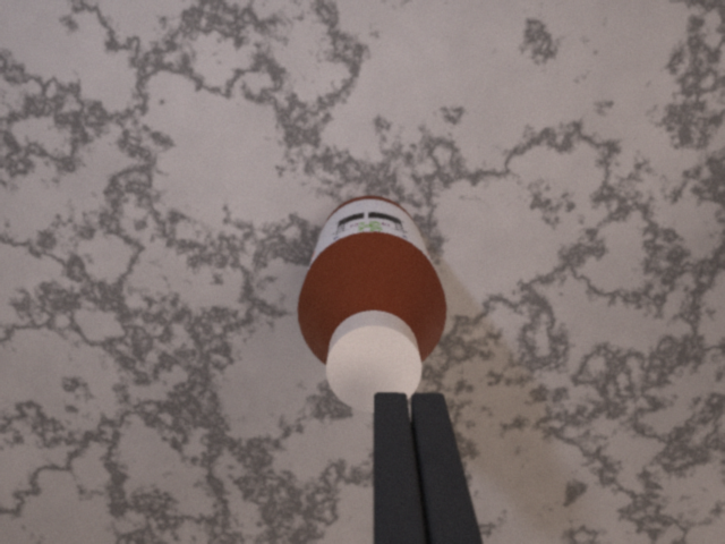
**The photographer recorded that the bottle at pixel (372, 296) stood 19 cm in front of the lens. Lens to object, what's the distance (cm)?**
19

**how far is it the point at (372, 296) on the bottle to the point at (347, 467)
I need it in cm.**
22.4

